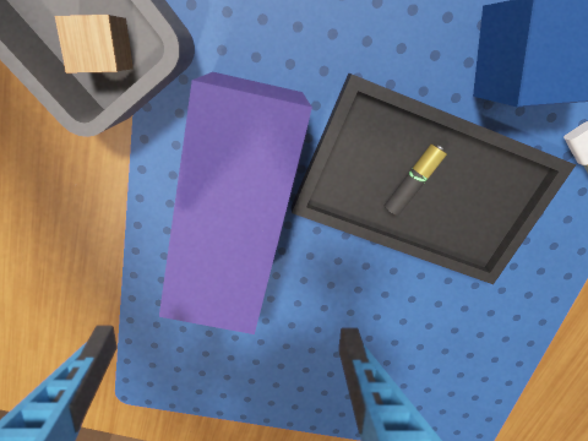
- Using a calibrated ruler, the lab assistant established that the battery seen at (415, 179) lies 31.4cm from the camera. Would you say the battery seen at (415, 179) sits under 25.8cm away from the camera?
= no
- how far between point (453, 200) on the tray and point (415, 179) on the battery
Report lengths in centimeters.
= 4.6
